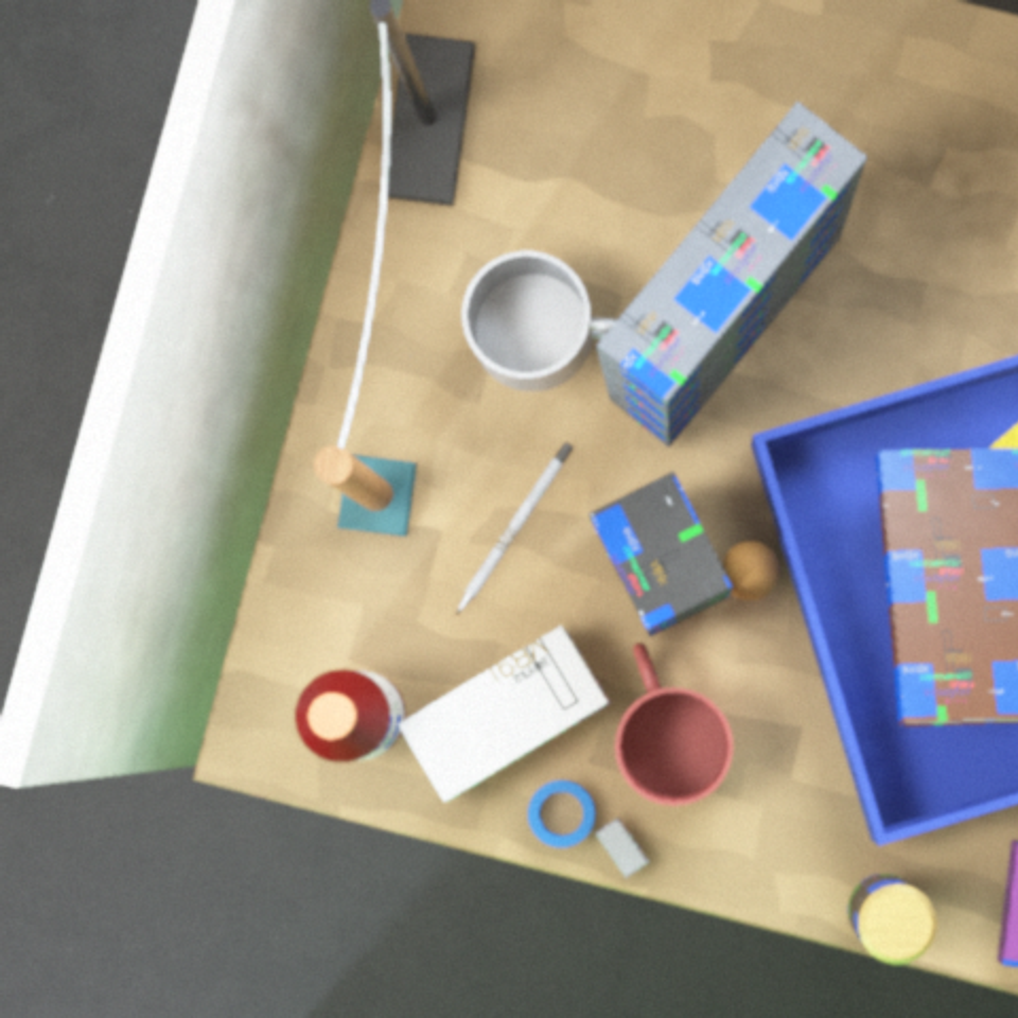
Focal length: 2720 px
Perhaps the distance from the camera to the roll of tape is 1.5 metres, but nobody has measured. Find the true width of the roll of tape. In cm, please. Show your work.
Distance ≈ 194.9 cm
Edges: (538, 791), (585, 837)
Size in the image = √((585 − 538)² + (837 − 791)²) = 66 px
Physical size = distance × size in the image ÷ focal length = 194.9 × 66 ÷ 2720 = 4.7 cm
